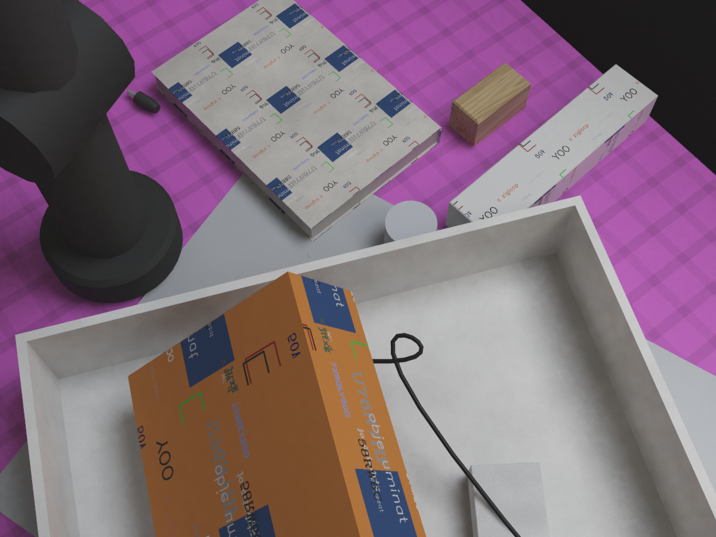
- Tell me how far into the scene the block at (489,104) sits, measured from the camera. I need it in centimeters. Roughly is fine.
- Close to 75 cm.
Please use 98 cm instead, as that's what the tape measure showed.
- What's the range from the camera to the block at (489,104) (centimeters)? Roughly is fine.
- It's 98 cm away.
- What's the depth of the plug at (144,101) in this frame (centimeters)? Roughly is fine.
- Depth: 102 cm.
